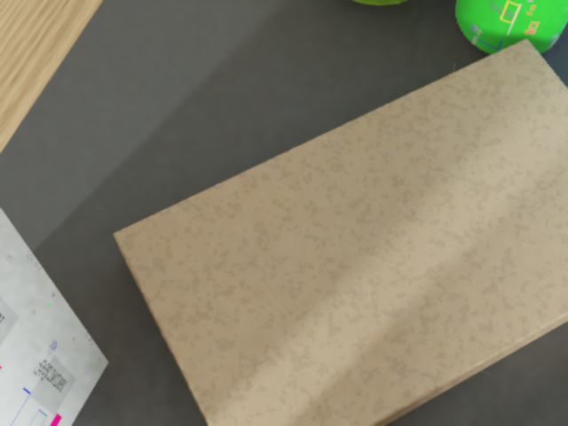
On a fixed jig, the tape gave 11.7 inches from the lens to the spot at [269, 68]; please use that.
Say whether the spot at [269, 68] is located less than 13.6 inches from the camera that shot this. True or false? true
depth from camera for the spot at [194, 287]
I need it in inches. 9.5 inches
